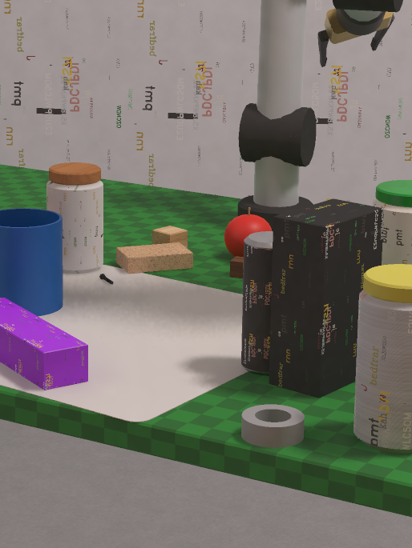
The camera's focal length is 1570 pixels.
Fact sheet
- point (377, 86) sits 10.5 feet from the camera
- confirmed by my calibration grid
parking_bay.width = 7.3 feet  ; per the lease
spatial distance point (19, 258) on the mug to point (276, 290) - 0.8 feet
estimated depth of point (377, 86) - 10.5 feet
